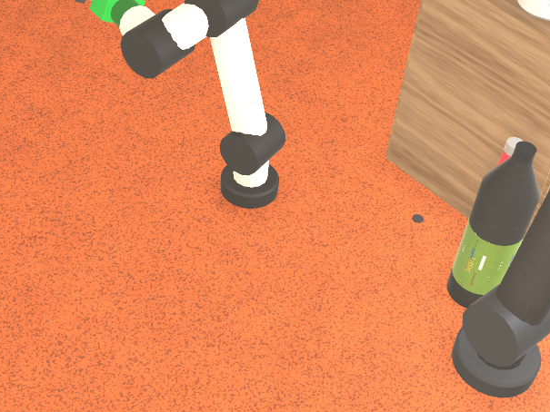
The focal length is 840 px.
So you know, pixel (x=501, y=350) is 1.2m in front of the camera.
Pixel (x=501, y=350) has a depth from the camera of 1.2m.
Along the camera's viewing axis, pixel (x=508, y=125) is 1.377m out.
